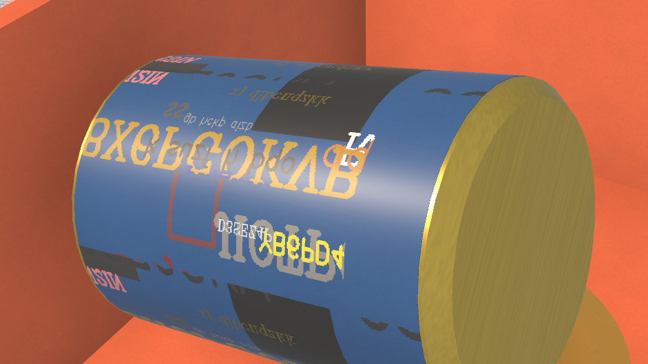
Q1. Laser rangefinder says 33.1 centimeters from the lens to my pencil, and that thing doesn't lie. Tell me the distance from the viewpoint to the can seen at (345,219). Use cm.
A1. Looks like 19.9 centimeters.

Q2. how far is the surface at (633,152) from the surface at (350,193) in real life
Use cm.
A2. roughly 19.6 centimeters

